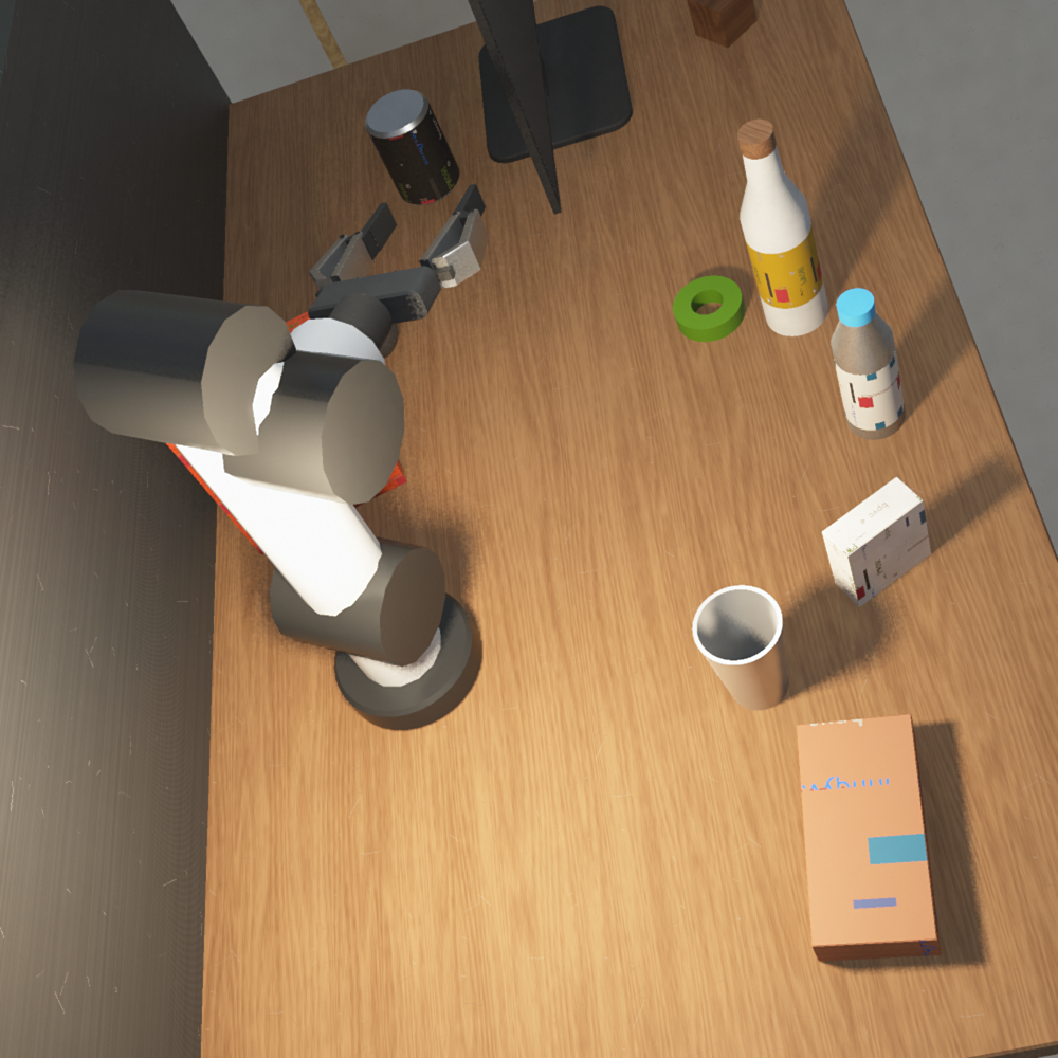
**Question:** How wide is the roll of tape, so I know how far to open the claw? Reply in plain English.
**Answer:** Somewhere near 6.6 cm.

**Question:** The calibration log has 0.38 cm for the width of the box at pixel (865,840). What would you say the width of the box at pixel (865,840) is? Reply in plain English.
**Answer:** About 8.7 cm, going by the photo. Is 0.38 cm a typo?

